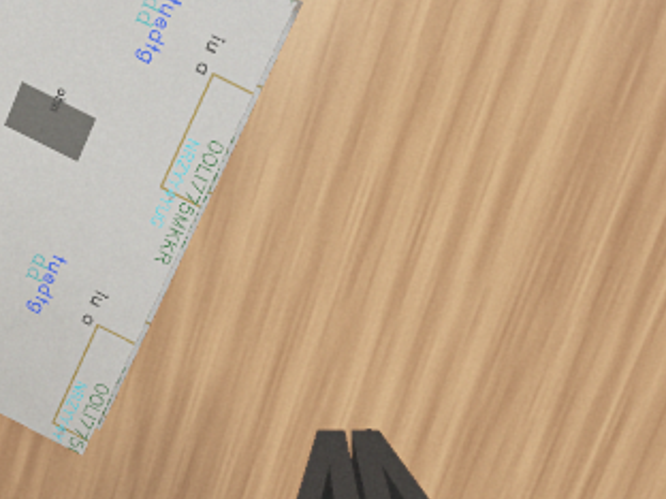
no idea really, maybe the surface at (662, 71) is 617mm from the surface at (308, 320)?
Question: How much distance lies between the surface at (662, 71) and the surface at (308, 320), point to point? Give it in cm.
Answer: around 9.8 centimetres

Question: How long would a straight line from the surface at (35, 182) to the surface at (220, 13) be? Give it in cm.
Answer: around 5.7 centimetres

